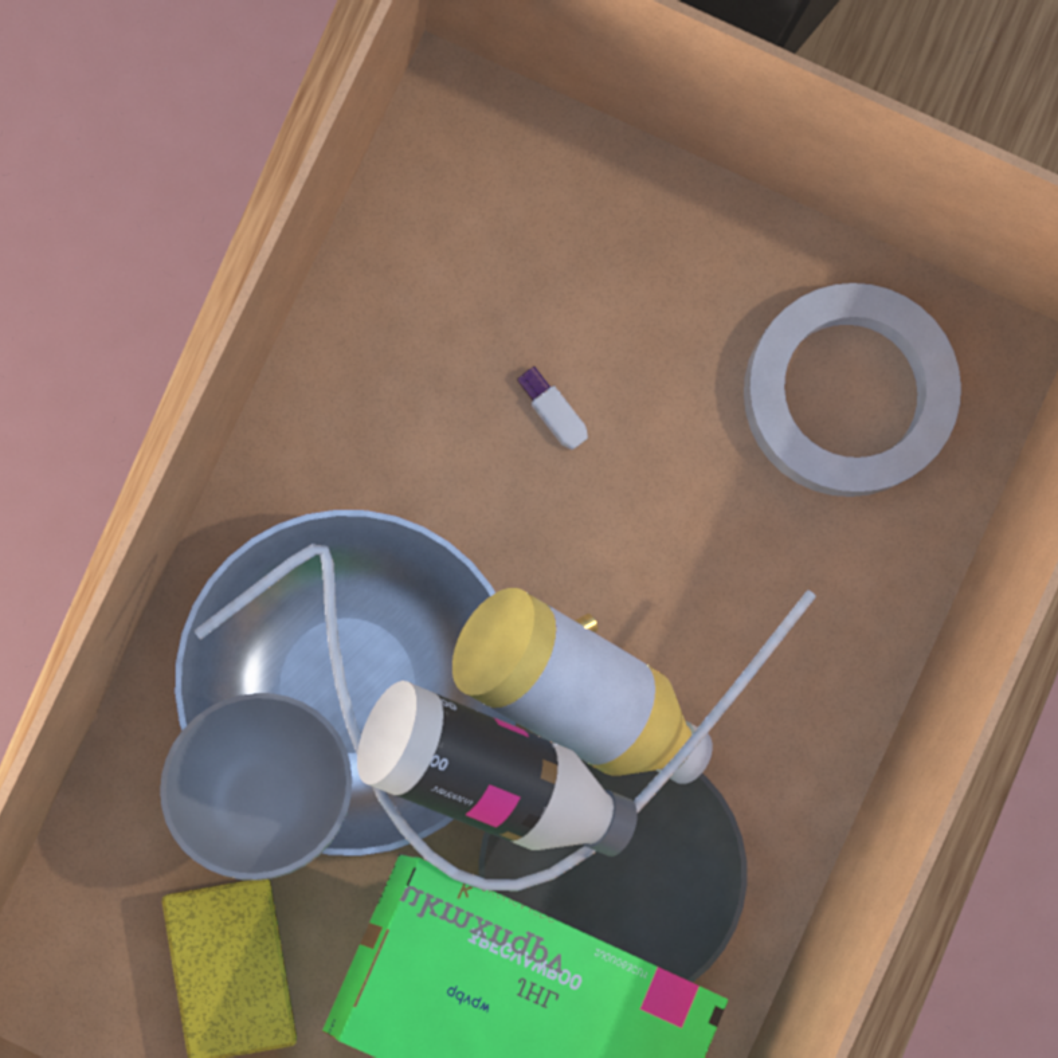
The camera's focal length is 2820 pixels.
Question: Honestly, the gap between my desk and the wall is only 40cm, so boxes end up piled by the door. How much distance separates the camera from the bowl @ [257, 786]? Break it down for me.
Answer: Actual size ≈ 9.7 cm
Opposite edges: (188, 854), (324, 718)
Apparent size = √((324 - 188)² + (854 - 718)²) = 192 px
Depth = focal length · actual size / apparent size = 2820 · 9.7 / 192 = 142.5 cm
